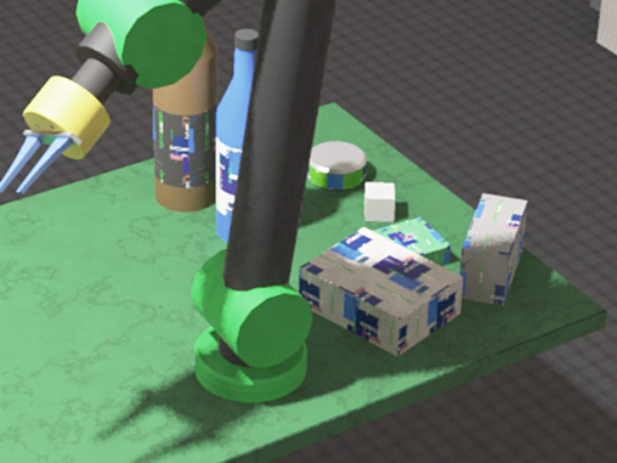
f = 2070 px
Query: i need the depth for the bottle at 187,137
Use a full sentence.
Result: In camera coordinates, the bottle at 187,137 has a depth of 280 cm.
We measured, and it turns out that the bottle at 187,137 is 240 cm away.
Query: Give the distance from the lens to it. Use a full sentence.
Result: The camera is separated from the bottle at 187,137 by 240 cm.
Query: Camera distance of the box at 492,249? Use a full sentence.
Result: In camera coordinates, the box at 492,249 has a depth of 229 cm.
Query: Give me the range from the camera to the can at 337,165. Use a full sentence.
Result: The can at 337,165 sits 250 cm from the camera.
